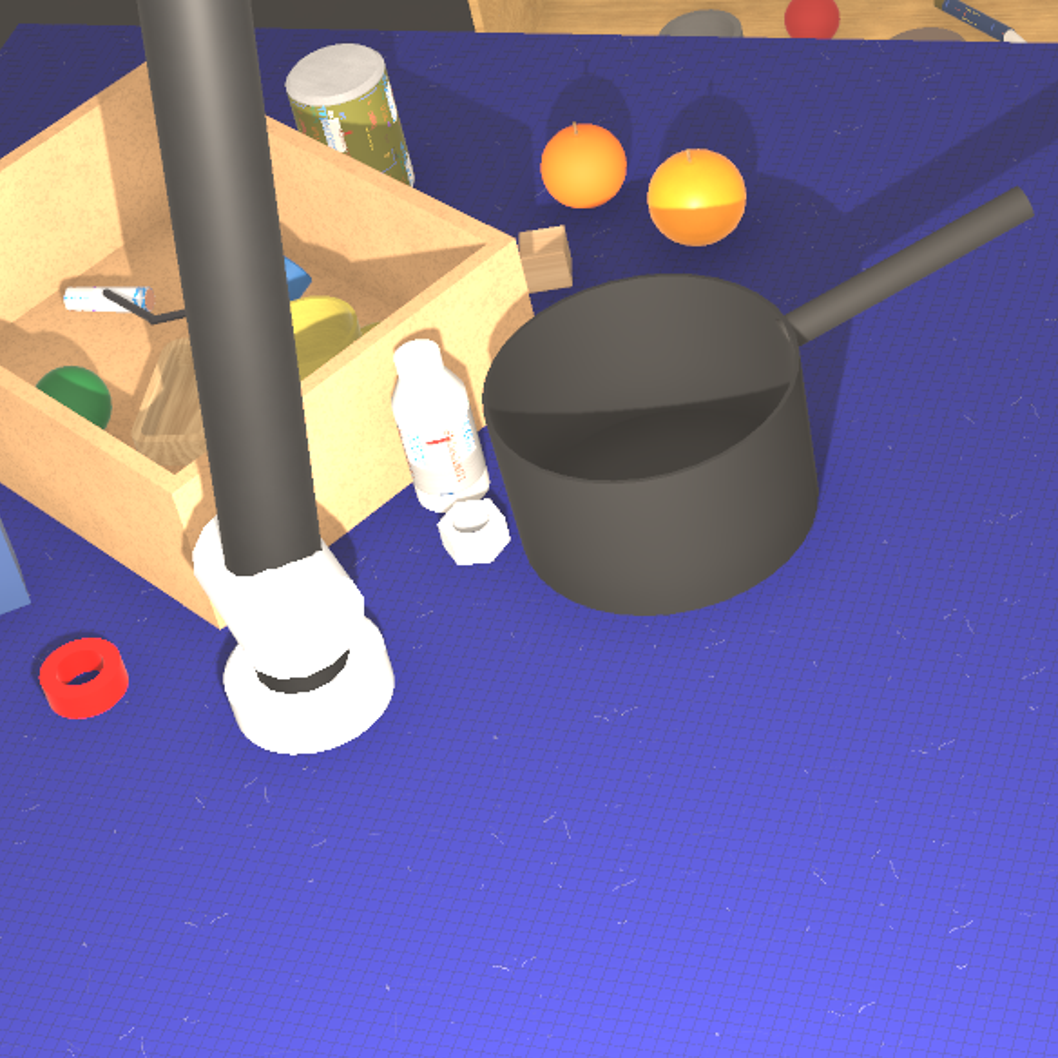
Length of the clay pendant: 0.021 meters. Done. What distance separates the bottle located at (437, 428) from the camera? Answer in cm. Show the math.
Real size ≈ 11.5 cm
Opposite edges: (412, 340), (457, 501)
Size in the image = √((457 − 412)² + (501 − 340)²) = 167 px
Focal length ≈ 3180 px
Distance = focal length × real size ÷ size in the image = 3180 × 11.5 ÷ 167 = 219.0 cm
